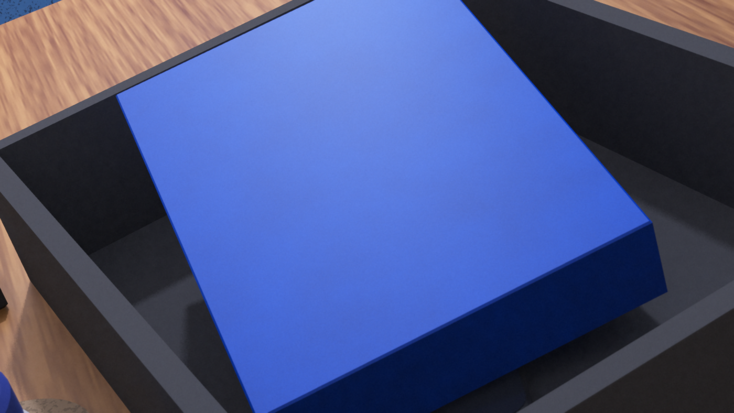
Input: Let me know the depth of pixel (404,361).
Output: roughly 20.2 in
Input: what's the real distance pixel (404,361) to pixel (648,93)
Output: roughly 7.4 in
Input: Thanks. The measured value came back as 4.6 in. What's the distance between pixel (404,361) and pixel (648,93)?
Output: 4.6 in
